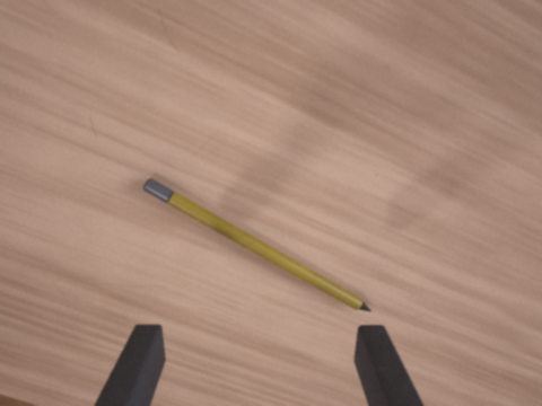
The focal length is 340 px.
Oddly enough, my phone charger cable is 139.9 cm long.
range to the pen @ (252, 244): 16.9 cm.
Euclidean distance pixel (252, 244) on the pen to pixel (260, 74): 7.9 cm.
